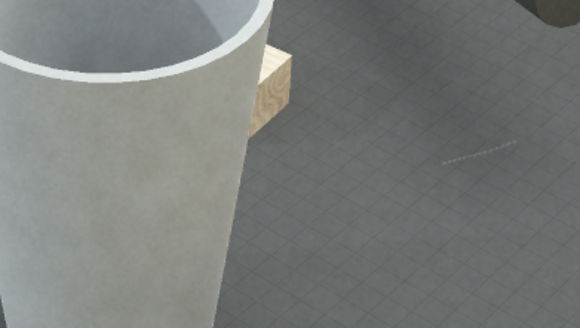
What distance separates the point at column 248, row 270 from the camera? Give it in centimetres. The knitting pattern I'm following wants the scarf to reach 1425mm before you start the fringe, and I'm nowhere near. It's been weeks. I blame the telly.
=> 47.4 centimeters
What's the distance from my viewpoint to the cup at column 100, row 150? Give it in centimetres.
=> 36.9 centimeters
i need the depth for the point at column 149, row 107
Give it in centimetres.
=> 36.2 centimeters
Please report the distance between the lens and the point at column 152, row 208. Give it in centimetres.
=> 38.5 centimeters
